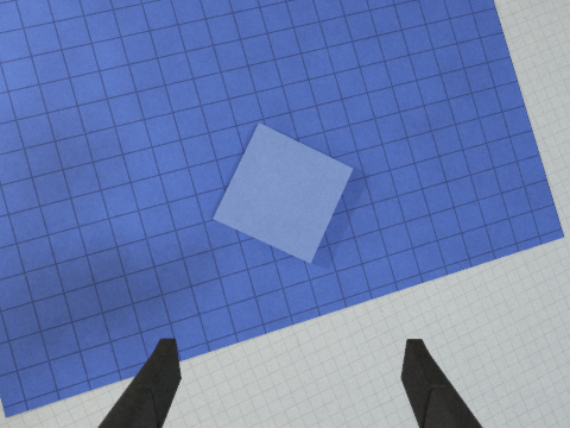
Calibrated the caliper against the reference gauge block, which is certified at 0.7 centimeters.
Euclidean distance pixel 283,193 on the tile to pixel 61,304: 23.9 centimeters
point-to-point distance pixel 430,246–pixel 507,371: 16.1 centimeters
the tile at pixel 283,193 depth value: 33.3 centimeters
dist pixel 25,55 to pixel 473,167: 47.4 centimeters
